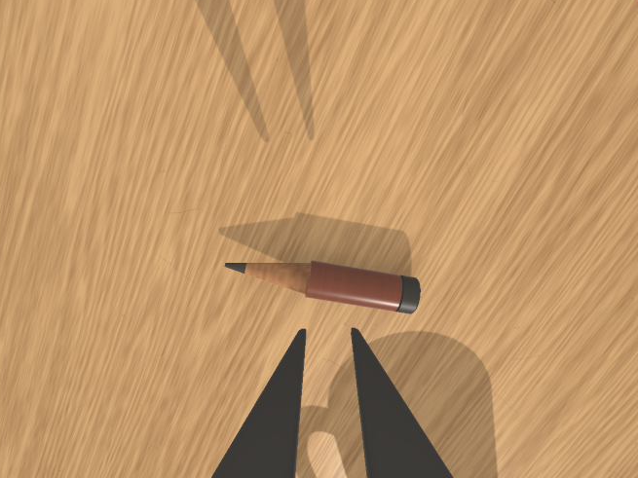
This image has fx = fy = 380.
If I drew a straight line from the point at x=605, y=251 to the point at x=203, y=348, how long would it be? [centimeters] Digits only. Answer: 21
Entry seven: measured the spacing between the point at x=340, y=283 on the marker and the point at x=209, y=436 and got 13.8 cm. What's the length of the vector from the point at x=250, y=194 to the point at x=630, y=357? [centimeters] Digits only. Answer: 24
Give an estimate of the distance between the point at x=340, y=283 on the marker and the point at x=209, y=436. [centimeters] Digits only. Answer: 13.8
